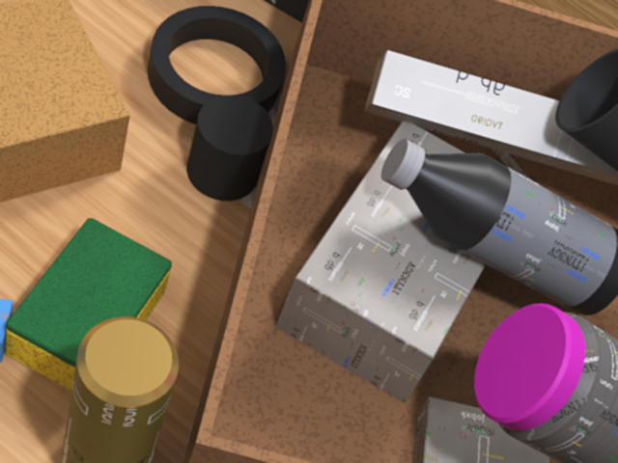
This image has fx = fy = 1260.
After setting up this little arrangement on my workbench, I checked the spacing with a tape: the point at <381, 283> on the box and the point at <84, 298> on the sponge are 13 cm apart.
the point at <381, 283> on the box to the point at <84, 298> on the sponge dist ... 13 cm
